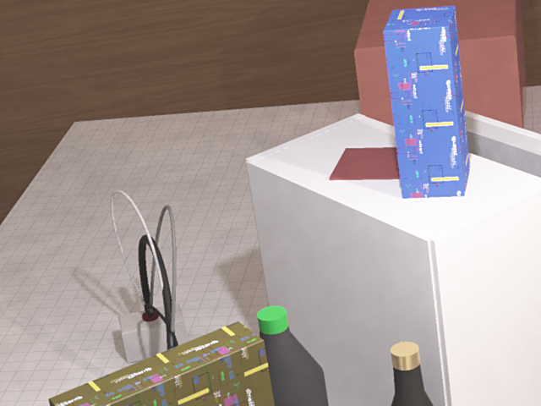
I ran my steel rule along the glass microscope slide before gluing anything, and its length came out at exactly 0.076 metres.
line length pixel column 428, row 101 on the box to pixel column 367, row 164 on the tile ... 0.17 metres
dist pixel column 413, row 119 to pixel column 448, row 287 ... 0.19 metres
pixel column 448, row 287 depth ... 1.53 metres
